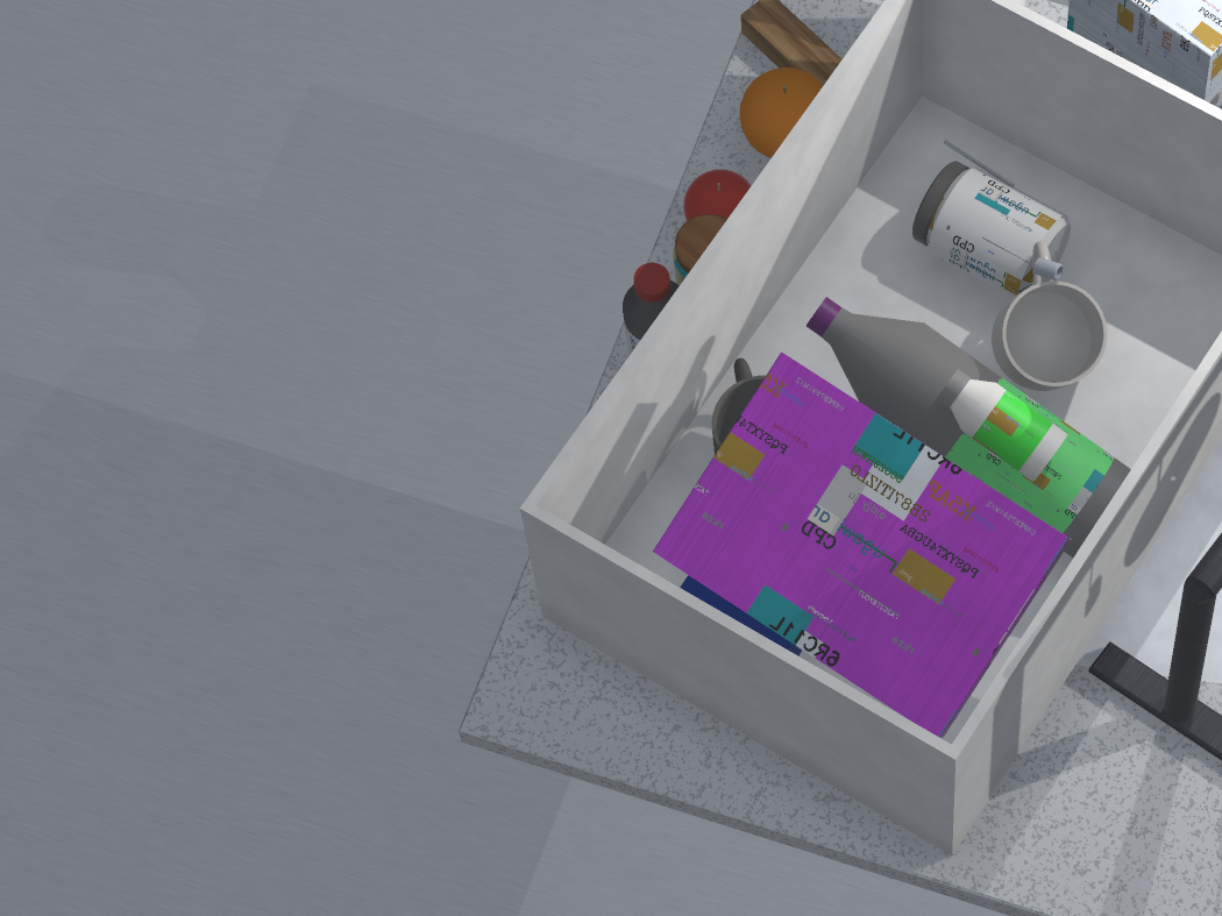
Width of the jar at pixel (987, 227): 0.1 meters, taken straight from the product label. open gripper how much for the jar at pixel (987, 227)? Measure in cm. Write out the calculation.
Real size ≈ 10.0 cm (your figure)
Answer: 10.0 cm
